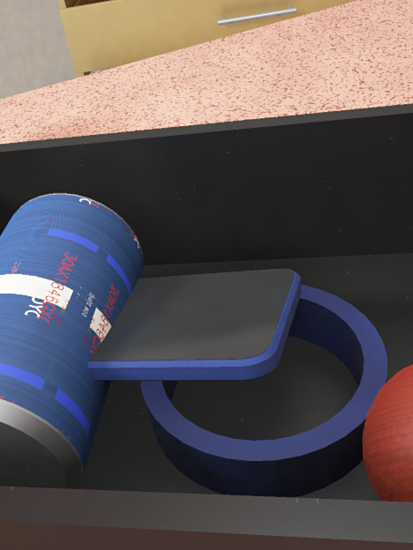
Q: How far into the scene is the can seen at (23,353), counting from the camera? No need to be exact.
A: around 19 cm
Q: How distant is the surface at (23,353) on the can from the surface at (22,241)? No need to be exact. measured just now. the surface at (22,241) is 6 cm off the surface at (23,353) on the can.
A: 6 cm
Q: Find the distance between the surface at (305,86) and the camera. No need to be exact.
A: around 48 cm
